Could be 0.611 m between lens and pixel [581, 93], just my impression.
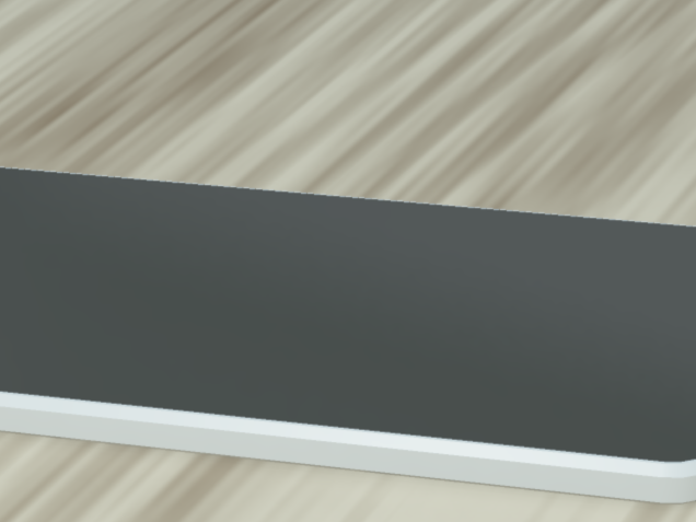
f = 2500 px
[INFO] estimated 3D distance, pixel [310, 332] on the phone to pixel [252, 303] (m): 0.014
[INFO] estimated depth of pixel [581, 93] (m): 0.515
